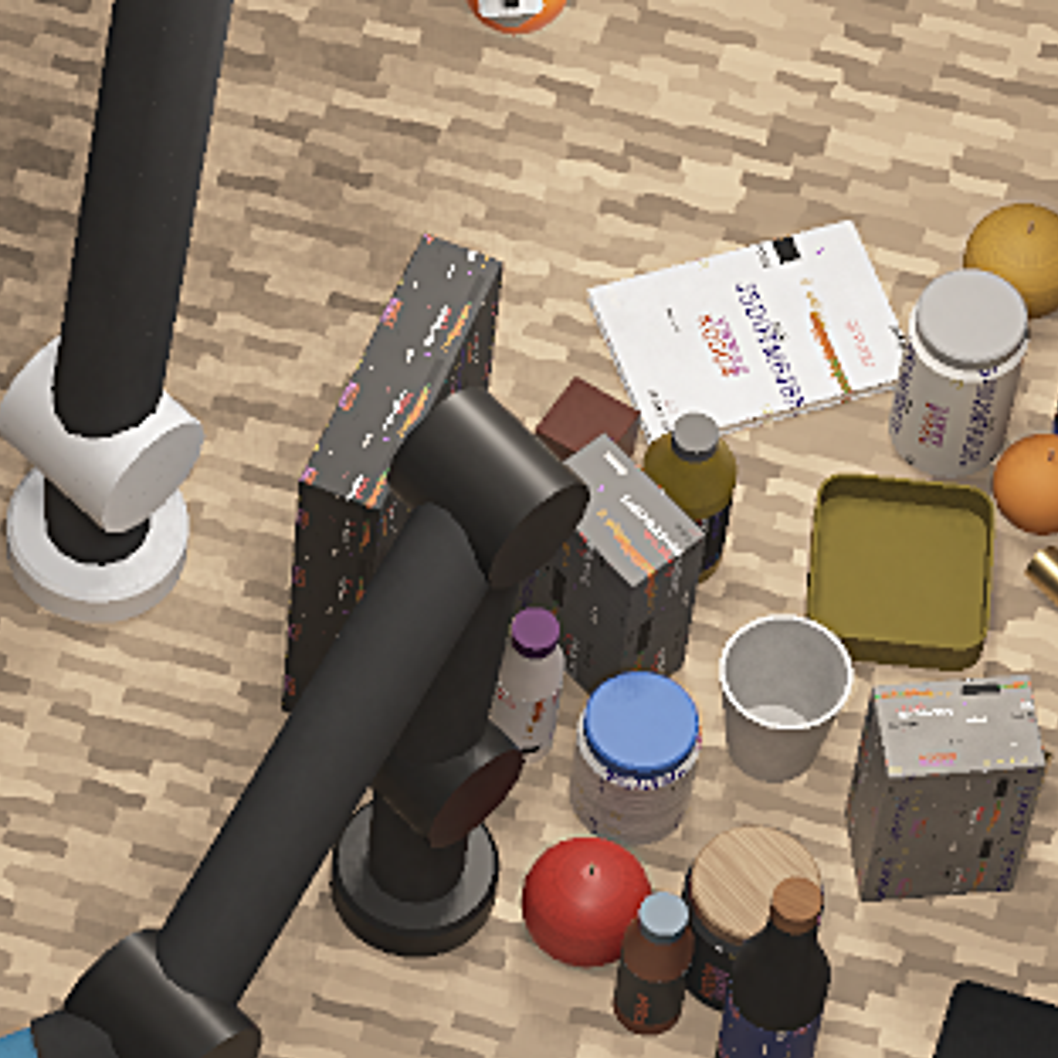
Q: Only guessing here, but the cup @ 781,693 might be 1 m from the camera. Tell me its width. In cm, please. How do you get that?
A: Depth ≈ 453.6 cm
Edges: (723, 698), (846, 698)
Size in the image = 846 - 723 = 123 px
Focal length ≈ 7080 px
Actual size = depth · size in the image / focal length = 453.6 · 123 / 7080 = 7.9 cm
